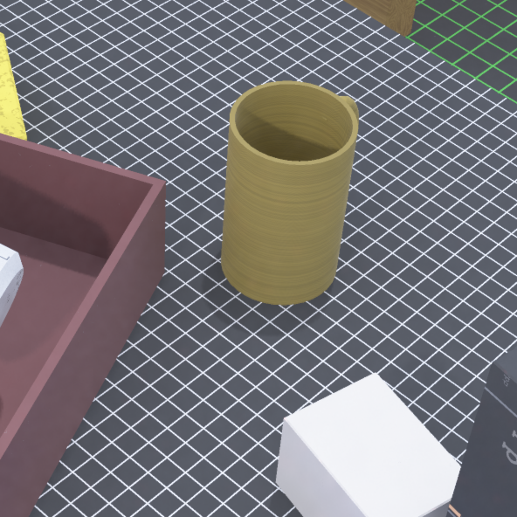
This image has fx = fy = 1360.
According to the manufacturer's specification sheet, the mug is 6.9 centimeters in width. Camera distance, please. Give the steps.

Physical span ≈ 6.9 cm (your figure)
Edge pixels: (225, 183), (346, 202)
Span in pixels = sqrt((346 - 225)^2 + (202 - 183)^2) = 122 px
Distance = focal length * physical span / span in pixels = 1360 * 6.9 / 122 = 76.9 cm
